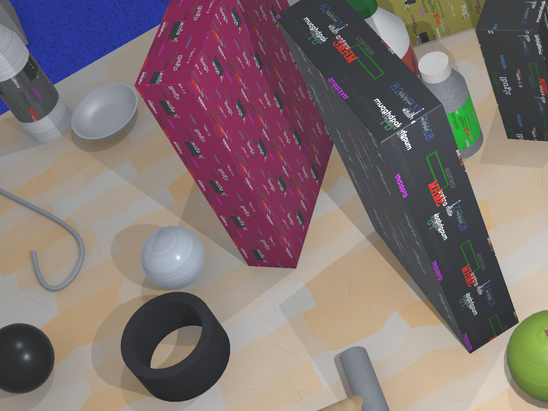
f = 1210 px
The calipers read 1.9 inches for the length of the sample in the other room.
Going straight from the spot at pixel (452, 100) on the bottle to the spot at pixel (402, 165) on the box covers 12 inches.
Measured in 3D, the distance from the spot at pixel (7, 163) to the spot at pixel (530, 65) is 26 inches.
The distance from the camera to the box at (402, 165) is 36 inches.
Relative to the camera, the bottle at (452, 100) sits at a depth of 47 inches.
